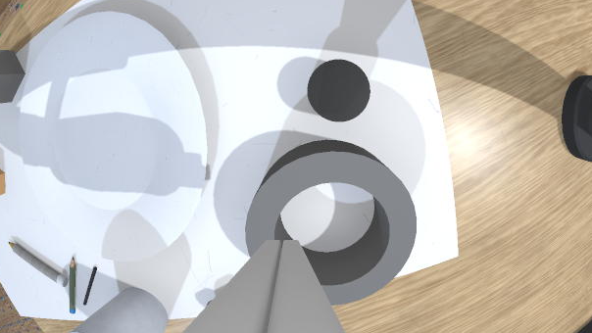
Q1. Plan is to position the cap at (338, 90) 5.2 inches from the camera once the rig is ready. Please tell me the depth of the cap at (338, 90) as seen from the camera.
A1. 7.1 inches

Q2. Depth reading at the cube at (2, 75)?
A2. 7 inches

